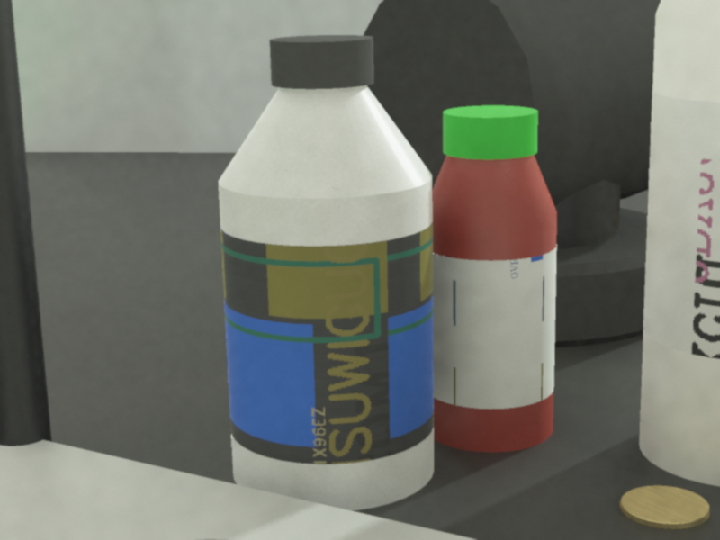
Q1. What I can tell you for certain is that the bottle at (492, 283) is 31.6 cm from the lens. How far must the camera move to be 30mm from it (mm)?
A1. 286mm

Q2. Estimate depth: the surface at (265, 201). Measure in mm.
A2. 279mm

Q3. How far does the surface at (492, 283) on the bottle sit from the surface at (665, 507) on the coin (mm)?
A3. 70mm

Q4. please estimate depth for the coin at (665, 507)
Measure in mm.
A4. 290mm

